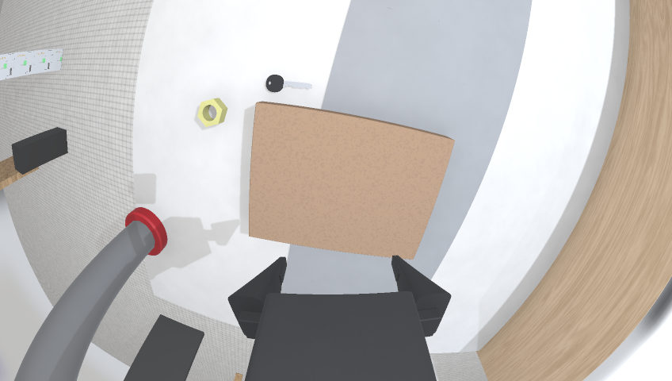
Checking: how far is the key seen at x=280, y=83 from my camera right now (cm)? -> 27
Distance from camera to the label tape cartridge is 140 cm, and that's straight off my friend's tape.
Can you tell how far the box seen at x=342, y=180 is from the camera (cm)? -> 29.2
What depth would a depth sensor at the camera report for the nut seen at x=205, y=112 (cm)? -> 27.5
